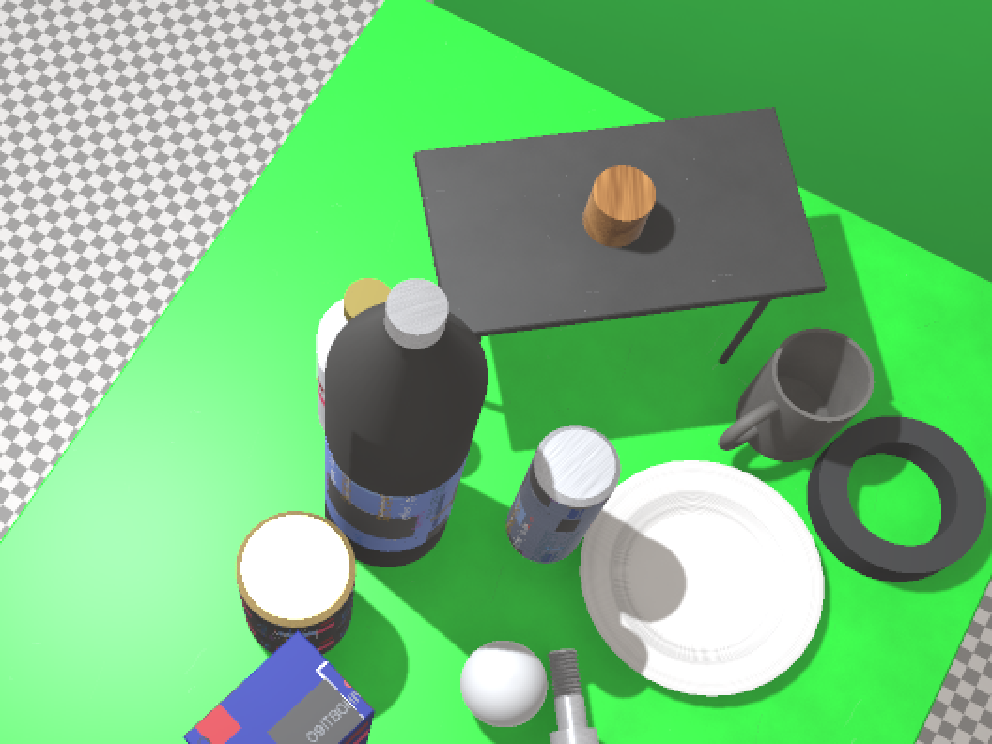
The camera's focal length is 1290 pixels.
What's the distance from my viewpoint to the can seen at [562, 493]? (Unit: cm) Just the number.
77.6

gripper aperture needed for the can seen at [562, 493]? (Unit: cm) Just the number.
5

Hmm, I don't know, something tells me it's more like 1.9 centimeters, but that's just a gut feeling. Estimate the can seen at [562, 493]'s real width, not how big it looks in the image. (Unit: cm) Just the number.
5

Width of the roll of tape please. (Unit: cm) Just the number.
11.3

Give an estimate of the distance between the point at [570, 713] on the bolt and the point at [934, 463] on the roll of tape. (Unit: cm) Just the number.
32.2

